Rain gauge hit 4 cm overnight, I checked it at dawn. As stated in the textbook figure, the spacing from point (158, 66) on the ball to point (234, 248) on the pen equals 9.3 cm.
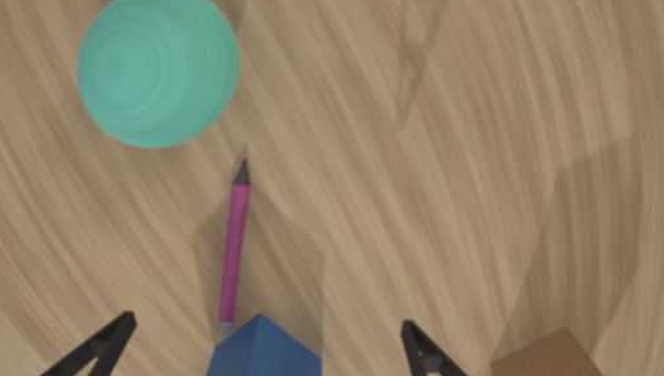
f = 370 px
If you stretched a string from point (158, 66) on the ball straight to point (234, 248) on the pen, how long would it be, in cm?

9.3 cm.

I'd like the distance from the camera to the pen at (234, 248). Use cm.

15.9 cm.

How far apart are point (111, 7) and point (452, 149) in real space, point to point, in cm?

14.2 cm.

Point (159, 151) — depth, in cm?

15.1 cm.

